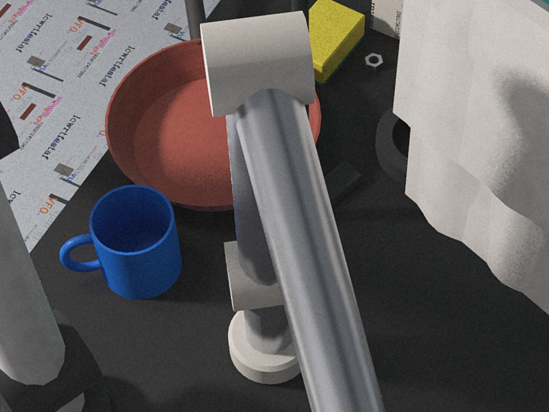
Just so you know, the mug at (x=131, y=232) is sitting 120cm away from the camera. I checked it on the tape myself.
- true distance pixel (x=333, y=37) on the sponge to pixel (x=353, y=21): 3cm.
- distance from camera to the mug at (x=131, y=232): 120cm.
